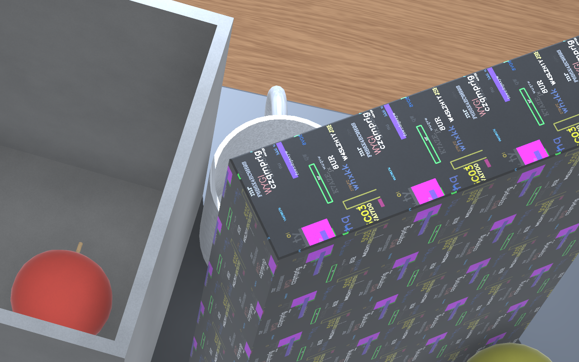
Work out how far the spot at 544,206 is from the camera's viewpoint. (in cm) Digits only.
82
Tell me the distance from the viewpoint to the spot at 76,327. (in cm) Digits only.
97.7
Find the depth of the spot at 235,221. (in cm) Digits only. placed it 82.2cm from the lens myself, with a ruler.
82.2
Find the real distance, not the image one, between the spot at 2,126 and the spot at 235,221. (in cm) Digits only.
35.6
